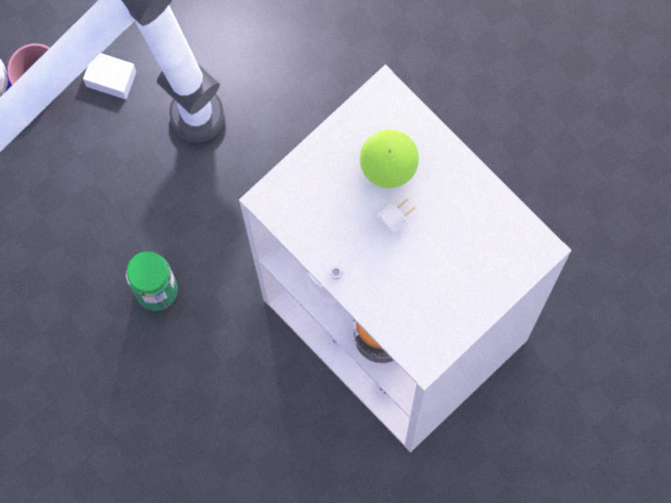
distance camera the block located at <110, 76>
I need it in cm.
around 308 centimeters

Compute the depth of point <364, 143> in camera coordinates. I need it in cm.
around 239 centimeters

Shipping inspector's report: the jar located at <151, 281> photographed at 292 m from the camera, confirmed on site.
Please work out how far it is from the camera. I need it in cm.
It looks closer to 292 centimeters, so I'd double-check that 292 m.

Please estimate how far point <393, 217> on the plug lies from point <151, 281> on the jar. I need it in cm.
around 62 centimeters

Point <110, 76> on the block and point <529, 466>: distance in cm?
around 83 centimeters

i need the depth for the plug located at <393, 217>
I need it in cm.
around 239 centimeters

